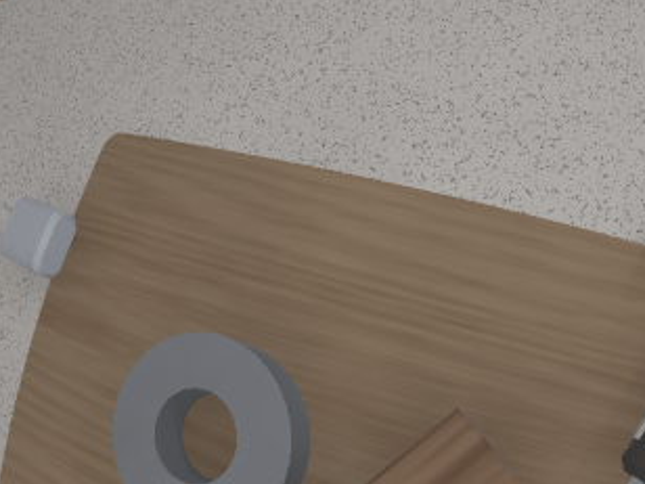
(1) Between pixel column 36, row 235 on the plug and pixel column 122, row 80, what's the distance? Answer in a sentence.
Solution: A string stretched from pixel column 36, row 235 on the plug to pixel column 122, row 80 would measure 87 mm.
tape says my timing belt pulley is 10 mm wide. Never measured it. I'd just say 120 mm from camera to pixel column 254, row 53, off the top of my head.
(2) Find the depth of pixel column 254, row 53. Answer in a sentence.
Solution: The distance from the camera to pixel column 254, row 53 is 250 mm.
